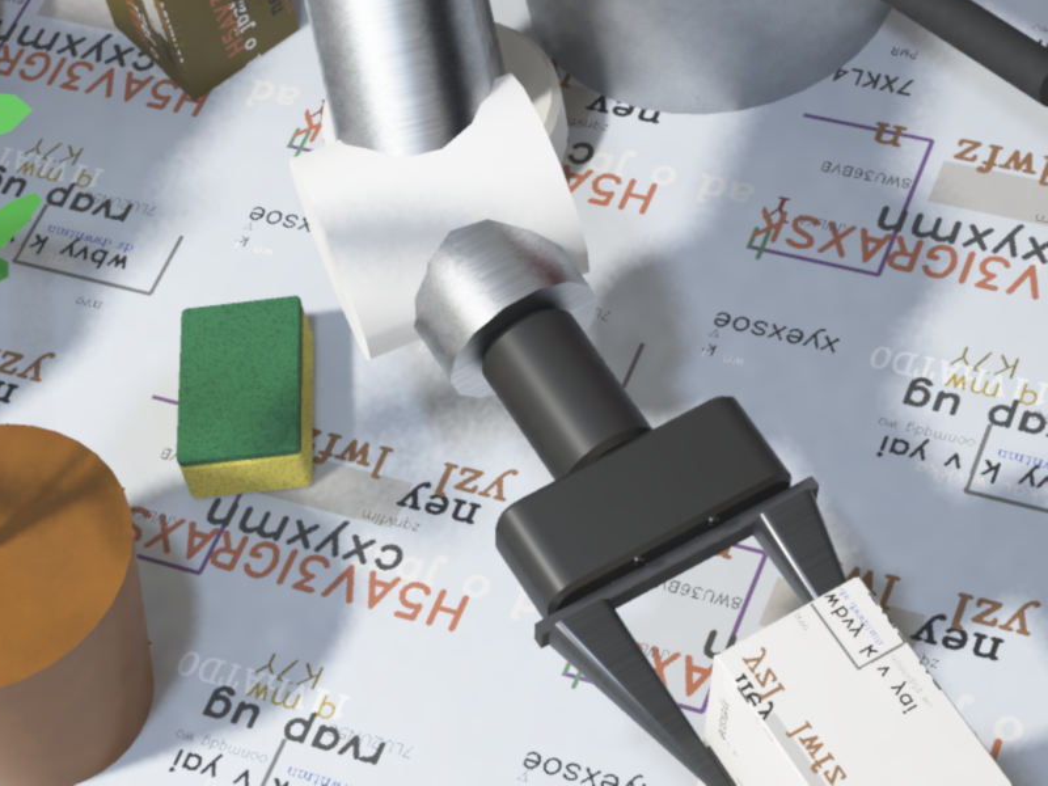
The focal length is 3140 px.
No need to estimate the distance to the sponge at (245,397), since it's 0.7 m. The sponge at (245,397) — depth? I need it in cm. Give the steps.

Depth = 70.0 cm (your figure)
There's nothing to calculate: the depth is 70.0 cm.
